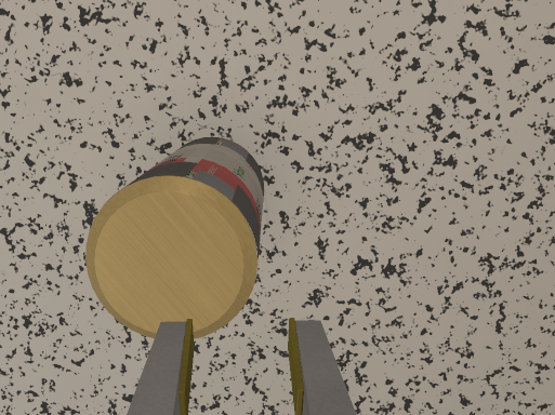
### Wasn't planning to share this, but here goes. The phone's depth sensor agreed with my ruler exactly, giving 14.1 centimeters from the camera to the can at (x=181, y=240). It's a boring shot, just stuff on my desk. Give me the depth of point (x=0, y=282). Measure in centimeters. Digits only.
25.9

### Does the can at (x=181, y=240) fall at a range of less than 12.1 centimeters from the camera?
No.

